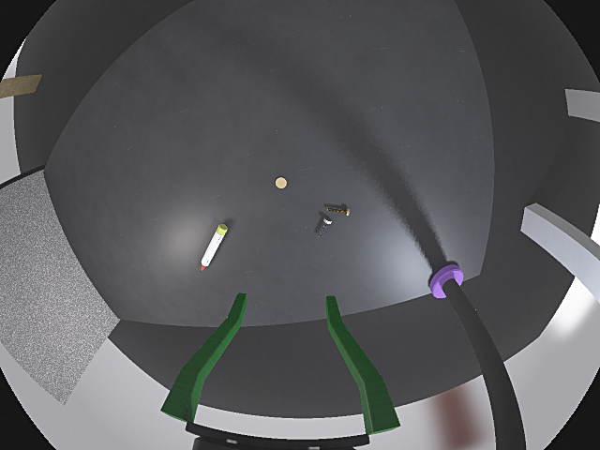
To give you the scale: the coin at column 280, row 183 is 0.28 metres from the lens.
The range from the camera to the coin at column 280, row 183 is 0.28 metres.
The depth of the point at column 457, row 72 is 0.183 metres.
